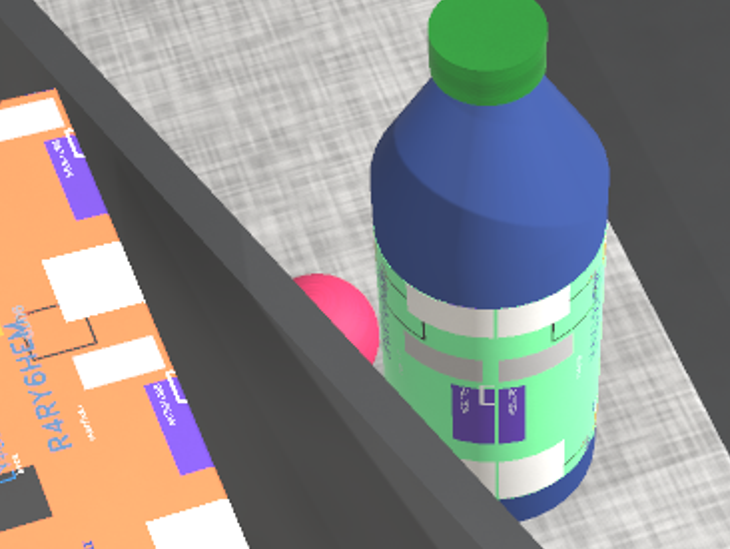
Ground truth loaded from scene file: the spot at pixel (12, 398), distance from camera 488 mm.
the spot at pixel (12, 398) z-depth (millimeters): 488
